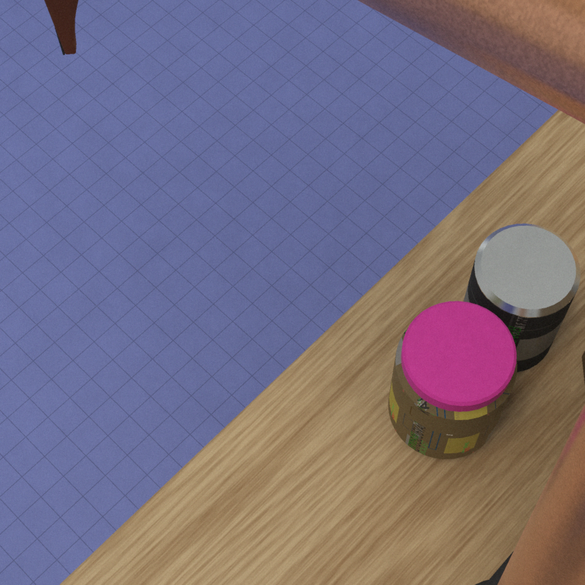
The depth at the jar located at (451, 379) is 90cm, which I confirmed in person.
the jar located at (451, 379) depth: 90cm
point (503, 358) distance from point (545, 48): 62.2cm
